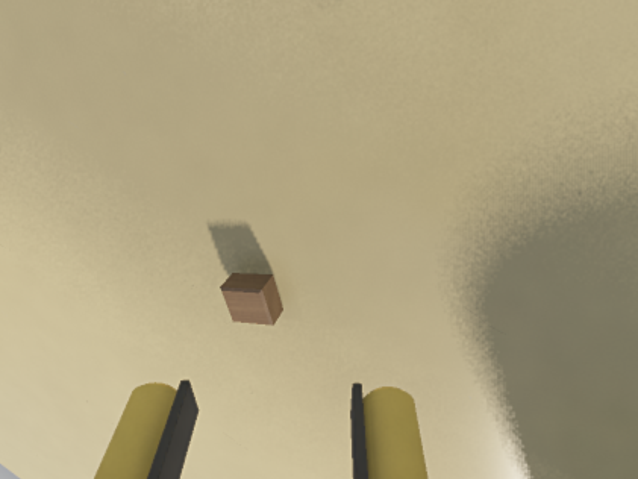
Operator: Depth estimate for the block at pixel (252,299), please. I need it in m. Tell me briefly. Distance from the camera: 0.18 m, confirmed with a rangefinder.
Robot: 0.18 m from the camera.
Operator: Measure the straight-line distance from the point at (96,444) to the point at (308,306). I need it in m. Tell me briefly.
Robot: It comes to 0.306 m.
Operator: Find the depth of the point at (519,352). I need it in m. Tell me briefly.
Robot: Depth: 0.163 m.
